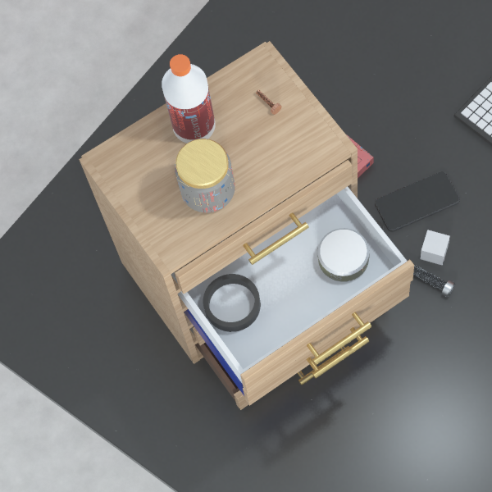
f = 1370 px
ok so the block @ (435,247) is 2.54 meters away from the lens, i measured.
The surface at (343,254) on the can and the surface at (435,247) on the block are 0.33 meters apart.
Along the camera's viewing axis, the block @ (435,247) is 2.54 meters out.
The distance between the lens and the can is 2.25 meters.
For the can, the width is 0.08 meters.
